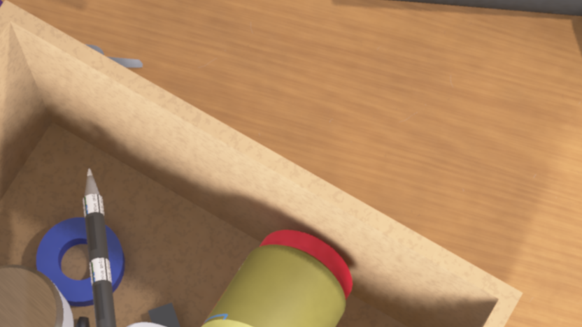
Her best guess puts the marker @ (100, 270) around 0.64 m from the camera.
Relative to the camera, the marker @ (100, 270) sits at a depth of 1.131 m.
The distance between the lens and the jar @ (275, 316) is 1.084 m.
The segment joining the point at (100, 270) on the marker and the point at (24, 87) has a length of 0.149 m.
